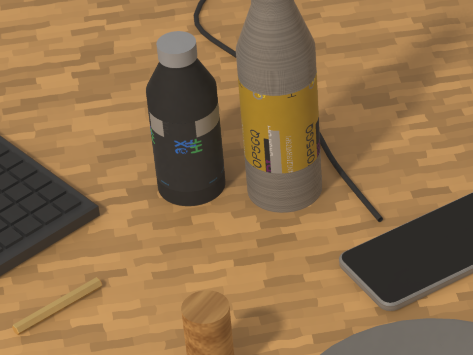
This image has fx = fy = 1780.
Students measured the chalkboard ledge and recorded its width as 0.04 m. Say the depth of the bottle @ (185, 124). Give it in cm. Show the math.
True size ~ 5.4 cm
Edges: (149, 122), (219, 115)
Size in the image = sqrt((219 - 149)**2 + (122 - 115)**2) = 70 px
Depth = focal length * true size / size in the image = 1780 * 5.4 / 70 = 137.3 cm
